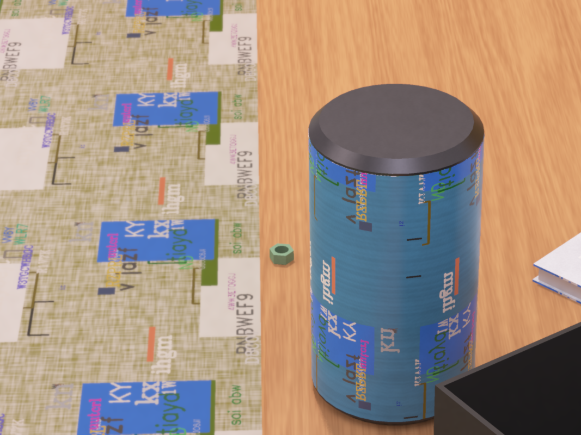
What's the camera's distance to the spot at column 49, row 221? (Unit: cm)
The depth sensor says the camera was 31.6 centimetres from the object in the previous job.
246.4 centimetres

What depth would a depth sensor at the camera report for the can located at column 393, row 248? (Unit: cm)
72.4 centimetres

